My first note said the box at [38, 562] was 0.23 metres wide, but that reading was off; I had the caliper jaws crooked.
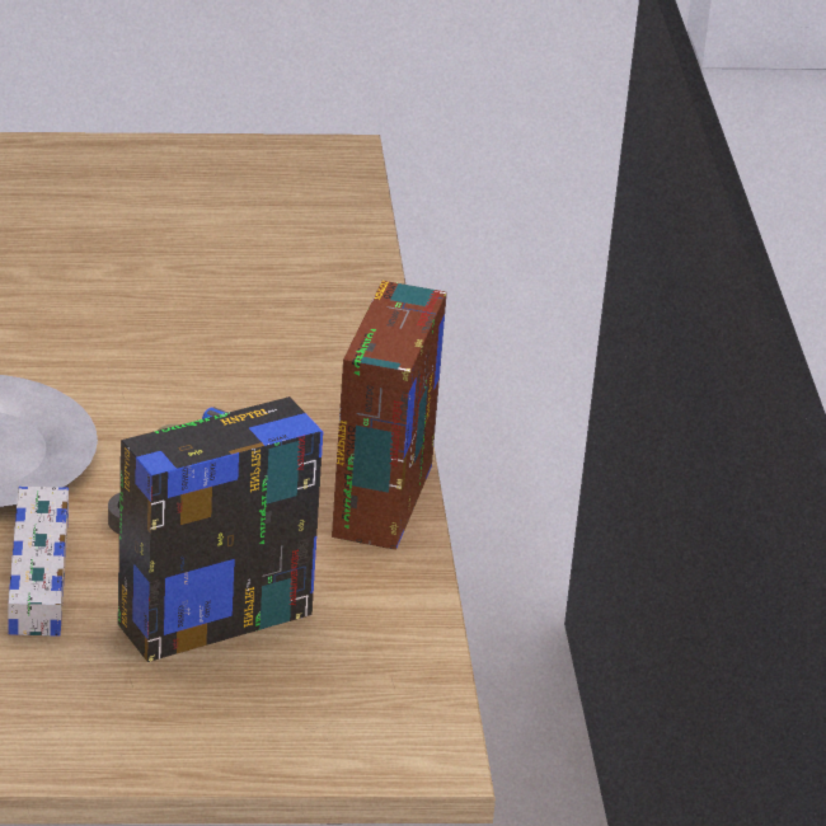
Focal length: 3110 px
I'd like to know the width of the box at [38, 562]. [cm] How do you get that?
Depth: about 281.2 cm
Edge pixels: (12, 559), (64, 562)
Span in pixels = sqrt((64 - 12)^2 + (562 - 559)^2) = 52 px
Real span = depth * span in pixels / focal length = 281.2 * 52 / 3110 = 4.7 cm
